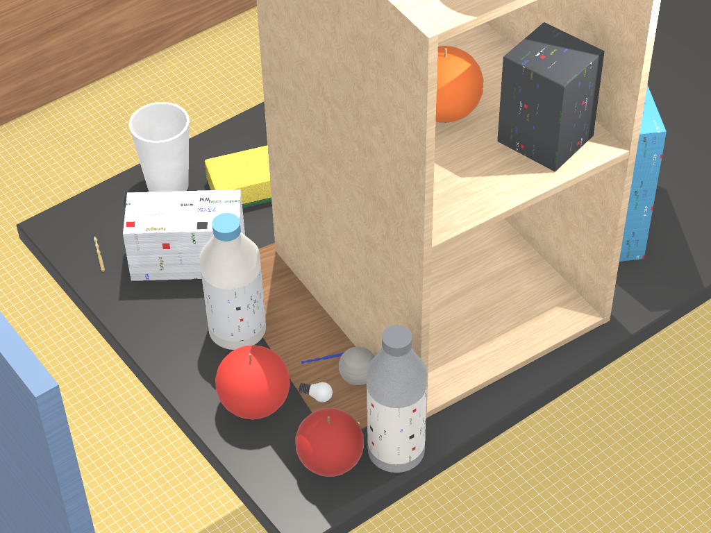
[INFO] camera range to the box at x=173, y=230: 6 feet
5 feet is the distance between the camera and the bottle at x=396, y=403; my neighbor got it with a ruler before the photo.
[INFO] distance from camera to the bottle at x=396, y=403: 5 feet
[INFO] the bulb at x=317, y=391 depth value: 5 feet
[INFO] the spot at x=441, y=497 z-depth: 8 feet
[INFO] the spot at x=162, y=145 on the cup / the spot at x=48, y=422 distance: 2 feet
